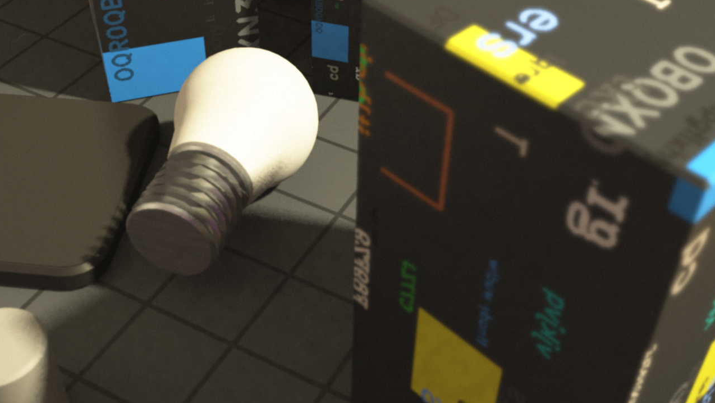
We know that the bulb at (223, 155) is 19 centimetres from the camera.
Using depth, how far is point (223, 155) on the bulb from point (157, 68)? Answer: Straight line: 5.8 centimetres.
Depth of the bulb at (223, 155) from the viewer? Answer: It's 19 centimetres.
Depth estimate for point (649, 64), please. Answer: It's 10.3 centimetres away.
